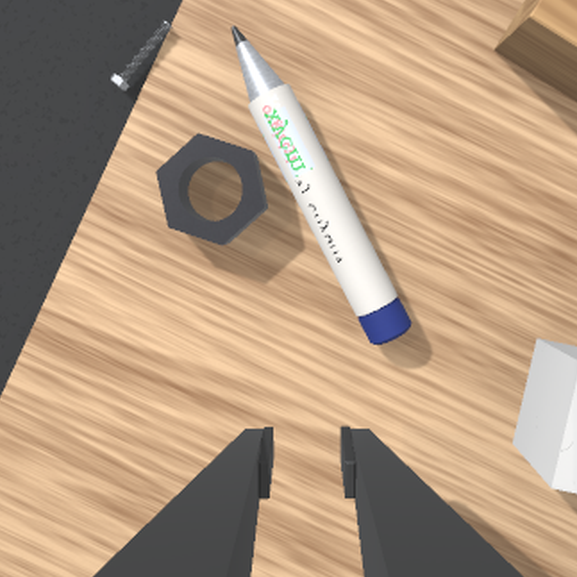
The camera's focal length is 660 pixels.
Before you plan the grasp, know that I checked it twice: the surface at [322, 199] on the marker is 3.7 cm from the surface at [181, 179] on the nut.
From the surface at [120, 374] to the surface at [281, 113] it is 8.6 cm.
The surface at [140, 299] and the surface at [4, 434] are 5.6 cm apart.
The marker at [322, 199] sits 16.8 cm from the camera.
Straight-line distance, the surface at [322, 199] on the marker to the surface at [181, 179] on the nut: 3.7 cm.
